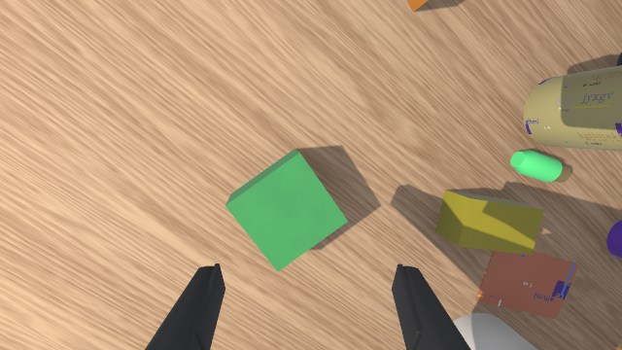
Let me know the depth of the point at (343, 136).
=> 0.22 meters
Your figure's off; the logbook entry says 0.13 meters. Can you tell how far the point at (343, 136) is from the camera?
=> 0.13 meters
